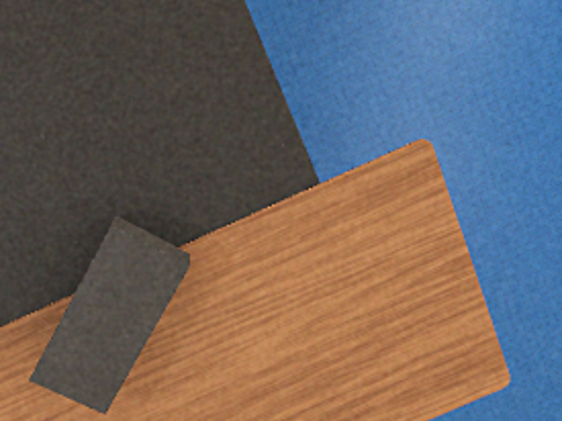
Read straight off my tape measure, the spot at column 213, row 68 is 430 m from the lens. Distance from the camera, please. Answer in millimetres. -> About 428mm, going by the photo. Is 430 m a typo?
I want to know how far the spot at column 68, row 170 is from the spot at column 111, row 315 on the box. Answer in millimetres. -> about 117mm
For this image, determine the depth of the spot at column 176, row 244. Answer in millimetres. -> about 450mm
